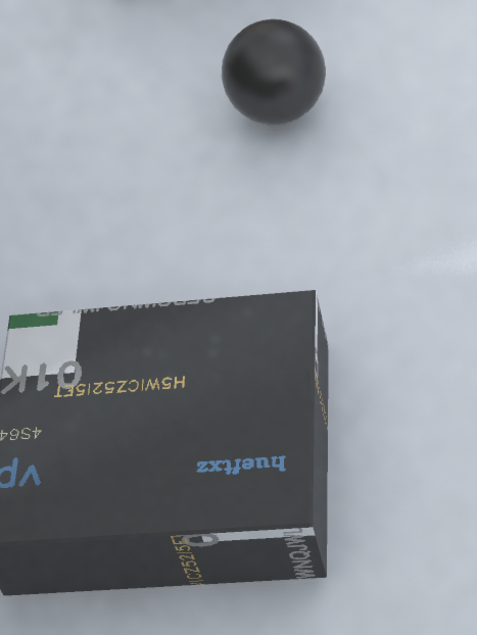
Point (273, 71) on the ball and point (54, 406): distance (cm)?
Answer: 12.7
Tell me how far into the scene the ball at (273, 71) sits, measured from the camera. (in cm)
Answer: 51.1
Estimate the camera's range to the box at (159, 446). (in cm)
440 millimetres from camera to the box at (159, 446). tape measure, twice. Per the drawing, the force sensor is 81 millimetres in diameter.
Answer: 44
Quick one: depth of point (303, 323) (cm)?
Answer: 45.6
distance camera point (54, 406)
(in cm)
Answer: 45.4
